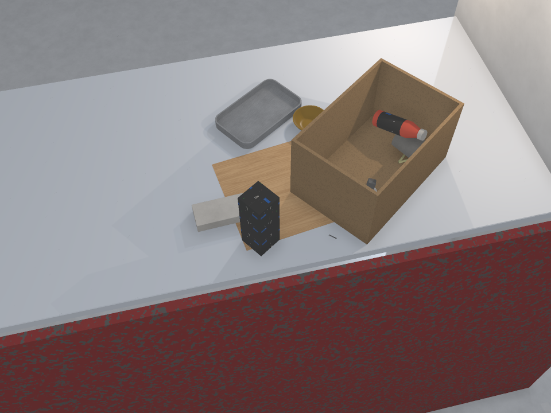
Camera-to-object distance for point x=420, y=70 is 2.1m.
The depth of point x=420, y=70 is 2.1m.
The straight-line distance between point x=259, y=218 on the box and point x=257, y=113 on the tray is 0.55m.
